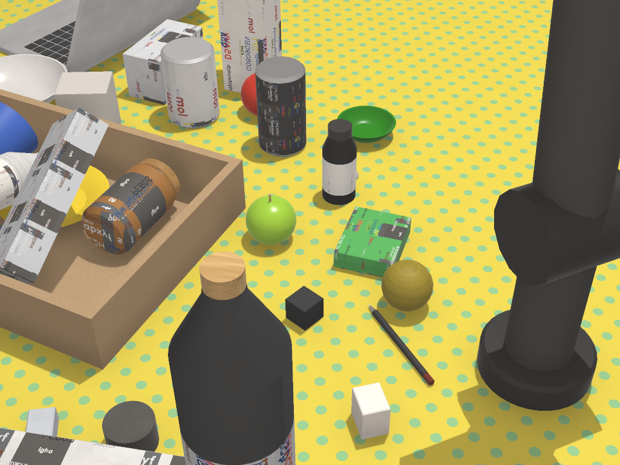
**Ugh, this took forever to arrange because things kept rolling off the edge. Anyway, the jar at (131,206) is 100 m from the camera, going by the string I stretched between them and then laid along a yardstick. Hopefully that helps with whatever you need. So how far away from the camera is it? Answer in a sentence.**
100 m can't be right. It looks like about 102.2 cm.

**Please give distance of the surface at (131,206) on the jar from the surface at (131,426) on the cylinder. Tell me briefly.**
Just about 29.5 cm.

